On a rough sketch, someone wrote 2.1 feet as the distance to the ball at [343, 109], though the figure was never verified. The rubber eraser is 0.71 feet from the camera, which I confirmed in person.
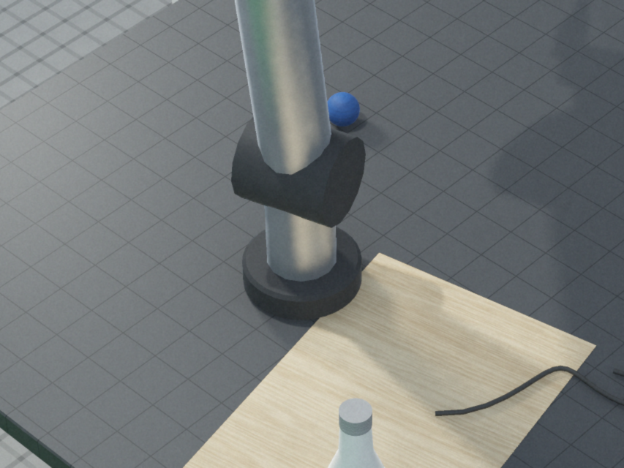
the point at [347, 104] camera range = 8.8 feet
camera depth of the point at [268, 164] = 7.8 feet
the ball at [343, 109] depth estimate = 8.8 feet
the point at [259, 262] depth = 8.2 feet
